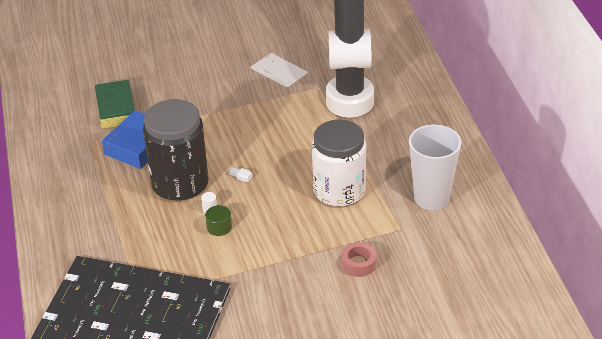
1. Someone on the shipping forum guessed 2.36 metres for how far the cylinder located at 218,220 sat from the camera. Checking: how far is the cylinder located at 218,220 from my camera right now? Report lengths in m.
I'd estimate 1.78 metres.
